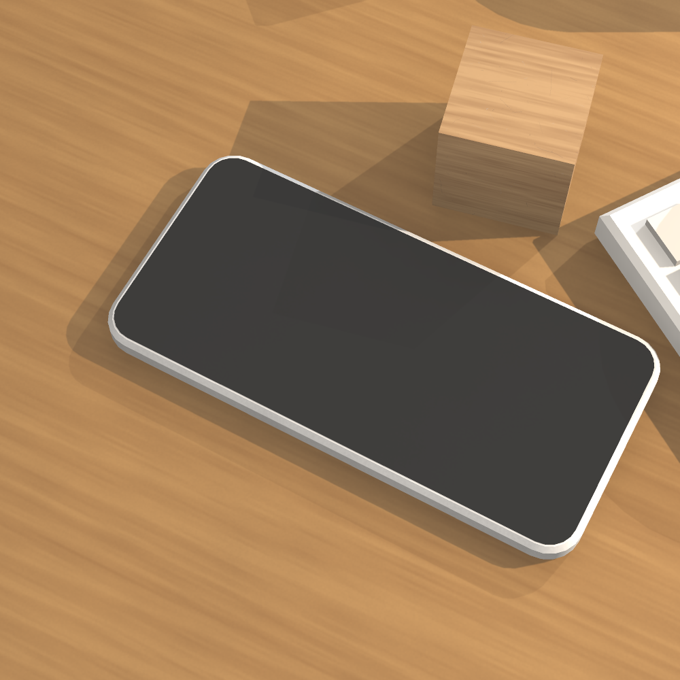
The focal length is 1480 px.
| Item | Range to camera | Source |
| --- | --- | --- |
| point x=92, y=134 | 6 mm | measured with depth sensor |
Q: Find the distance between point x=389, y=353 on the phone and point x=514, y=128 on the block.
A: 73 mm
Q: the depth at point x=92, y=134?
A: 6 mm can't be right. It looks like about 467 mm.
